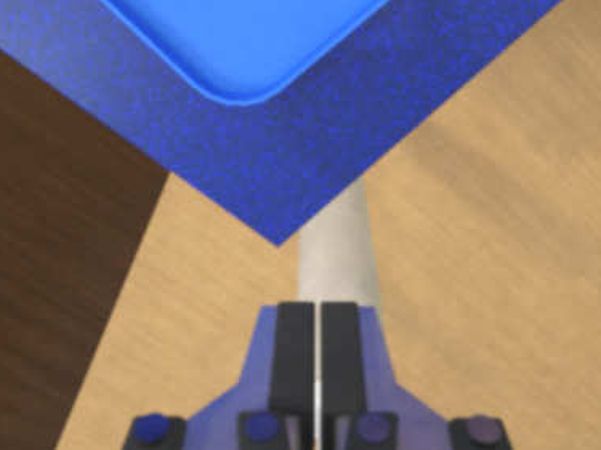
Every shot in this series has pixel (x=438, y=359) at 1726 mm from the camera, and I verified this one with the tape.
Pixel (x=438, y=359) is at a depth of 1726 mm.
